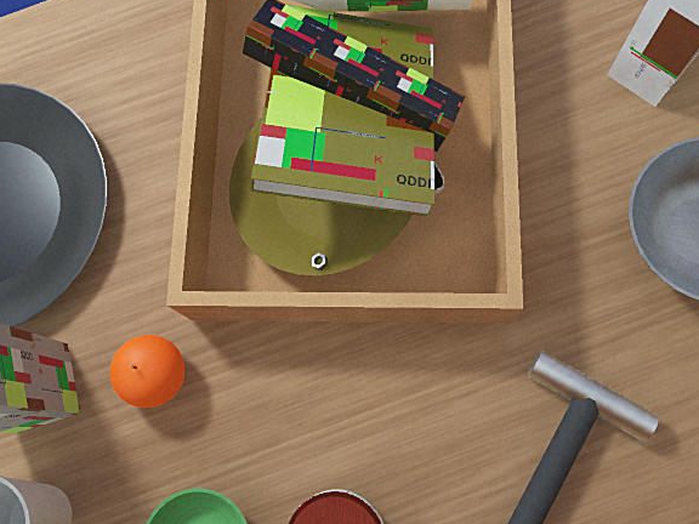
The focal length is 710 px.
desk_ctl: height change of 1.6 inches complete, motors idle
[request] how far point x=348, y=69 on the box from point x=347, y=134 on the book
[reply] ~2.2 inches
